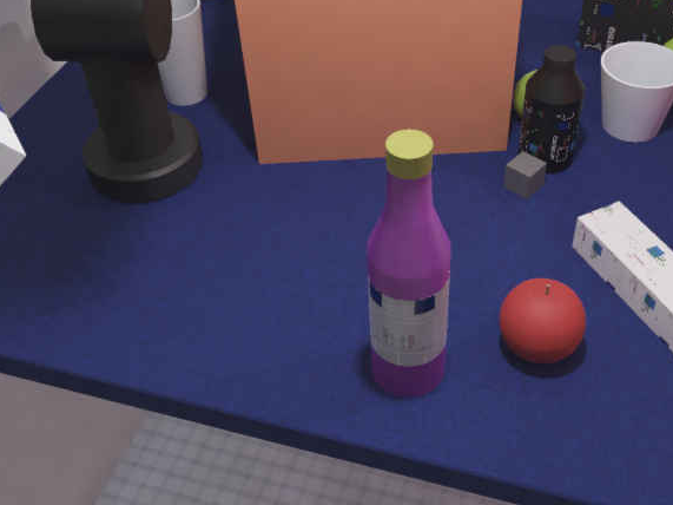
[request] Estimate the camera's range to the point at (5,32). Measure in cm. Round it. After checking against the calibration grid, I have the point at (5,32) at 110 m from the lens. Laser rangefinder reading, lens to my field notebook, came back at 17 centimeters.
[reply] 110 m can't be right. It looks like about 109 centimeters.
